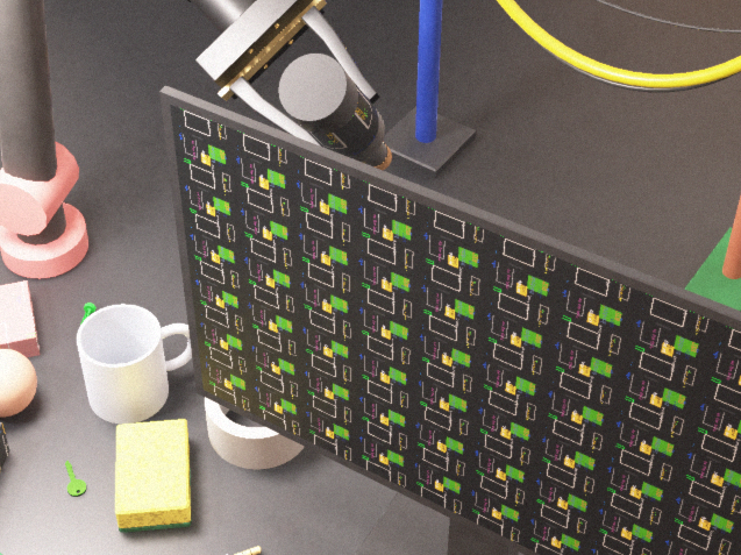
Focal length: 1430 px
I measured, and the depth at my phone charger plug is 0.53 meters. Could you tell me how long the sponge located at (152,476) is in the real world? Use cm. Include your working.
Depth ≈ 133.5 cm
Opposite edges: (150, 422), (153, 528)
Span in the image = √((153 − 150)² + (528 − 422)²) = 106 px
Physical span = depth × span in the image ÷ focal length = 133.5 × 106 ÷ 1430 = 9.9 cm
